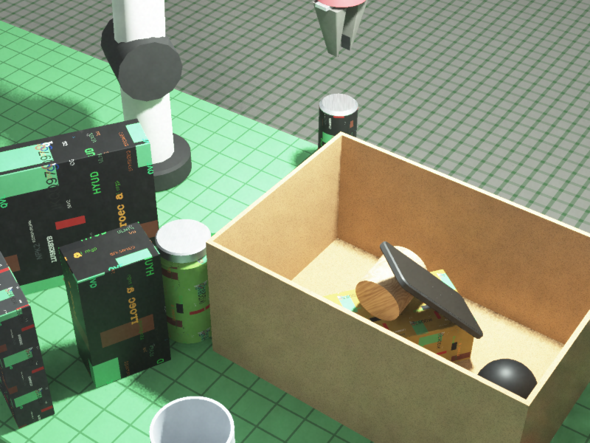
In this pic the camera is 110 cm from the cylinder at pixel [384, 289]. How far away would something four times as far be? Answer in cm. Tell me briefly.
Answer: That would be 440 cm.
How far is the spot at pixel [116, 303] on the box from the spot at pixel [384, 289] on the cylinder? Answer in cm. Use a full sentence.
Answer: Between the spot at pixel [116, 303] on the box and the spot at pixel [384, 289] on the cylinder, the distance is 29.6 cm.
